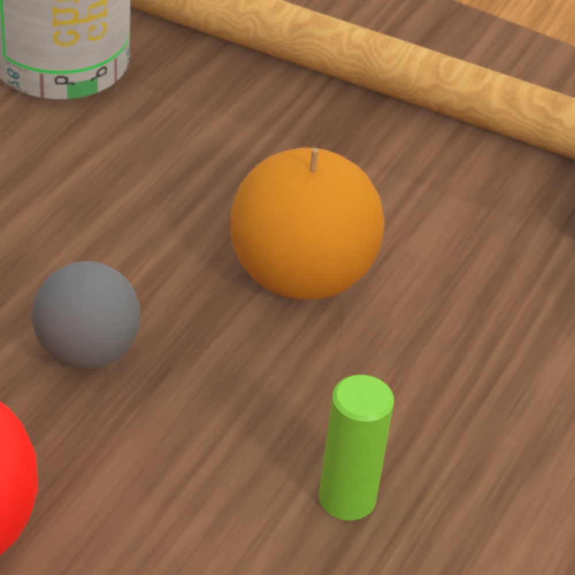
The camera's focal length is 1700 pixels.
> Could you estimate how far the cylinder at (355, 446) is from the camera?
Roughly 56.5 centimetres.
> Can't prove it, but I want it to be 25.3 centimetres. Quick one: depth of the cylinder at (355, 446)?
Roughly 56.5 centimetres.
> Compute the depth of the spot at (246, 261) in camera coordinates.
Roughly 64.8 centimetres.
